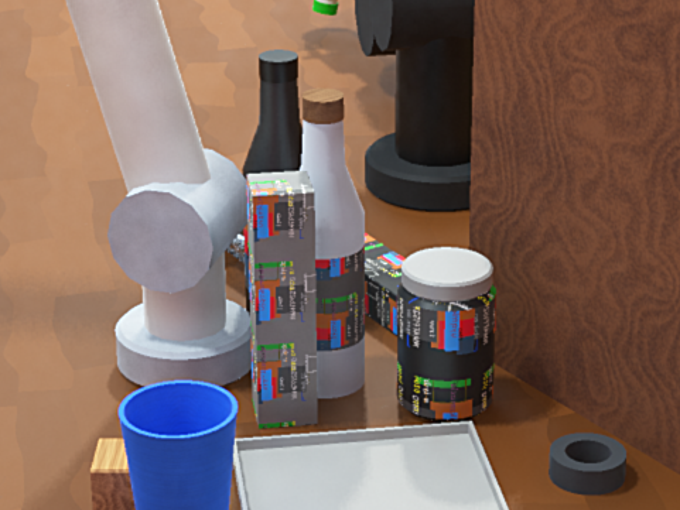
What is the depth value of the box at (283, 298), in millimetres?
1334
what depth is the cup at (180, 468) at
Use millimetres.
1154
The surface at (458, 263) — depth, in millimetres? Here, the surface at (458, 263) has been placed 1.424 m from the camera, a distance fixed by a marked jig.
1424
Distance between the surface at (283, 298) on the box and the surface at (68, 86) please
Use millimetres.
845
